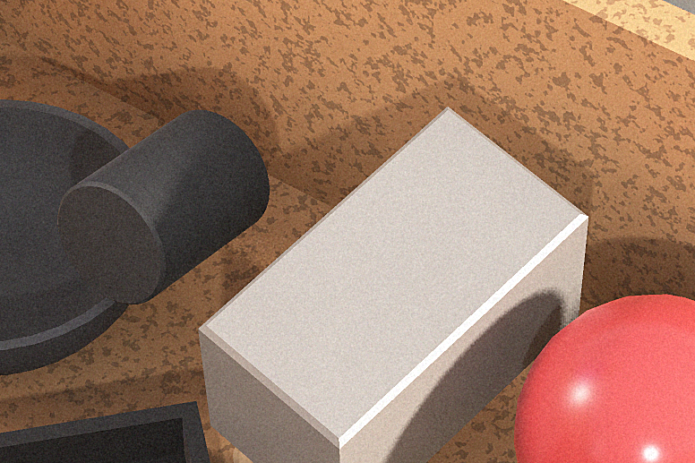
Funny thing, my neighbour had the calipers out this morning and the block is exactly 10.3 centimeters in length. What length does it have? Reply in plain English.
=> The longest visible dimension of the block is 10.3 centimeters.
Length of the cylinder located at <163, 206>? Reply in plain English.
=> The true length of the cylinder located at <163, 206>, not its pixel size, is 5.8 centimeters.
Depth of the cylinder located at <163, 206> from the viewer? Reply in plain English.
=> The distance from the camera to the cylinder located at <163, 206> is 76.2 centimeters.
